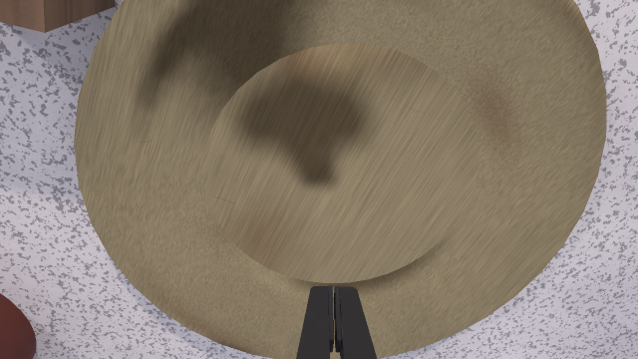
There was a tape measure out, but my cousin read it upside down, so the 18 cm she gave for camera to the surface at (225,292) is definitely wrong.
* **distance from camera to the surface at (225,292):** 18.3 cm
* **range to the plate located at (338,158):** 16 cm
